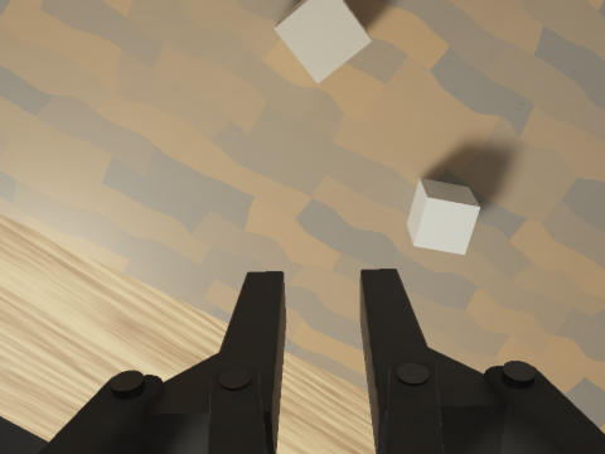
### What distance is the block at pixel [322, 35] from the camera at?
about 31.5cm

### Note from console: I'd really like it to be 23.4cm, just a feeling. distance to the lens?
about 31.5cm

